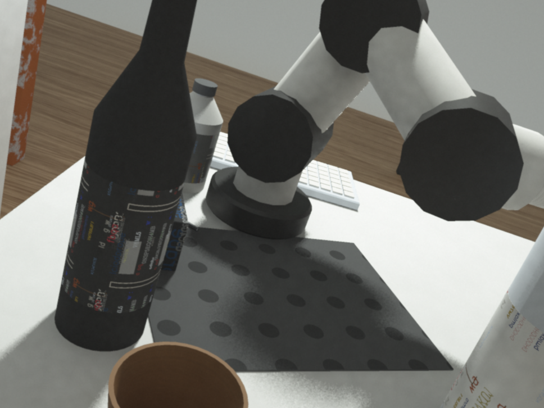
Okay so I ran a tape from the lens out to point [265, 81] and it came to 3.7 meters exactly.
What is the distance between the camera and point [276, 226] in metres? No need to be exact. 0.54 meters
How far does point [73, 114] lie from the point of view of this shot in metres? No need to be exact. 2.27 meters
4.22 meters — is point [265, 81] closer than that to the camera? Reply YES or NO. YES
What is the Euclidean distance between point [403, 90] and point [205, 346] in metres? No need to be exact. 0.23 meters
